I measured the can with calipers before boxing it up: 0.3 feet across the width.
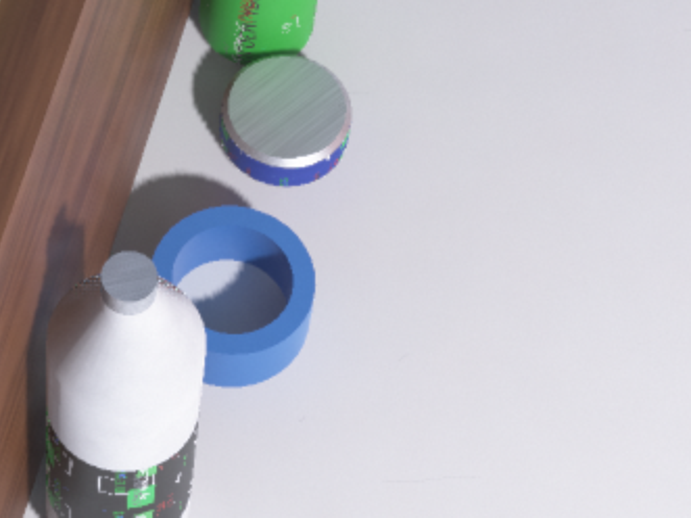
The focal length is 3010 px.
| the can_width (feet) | 0.3 |
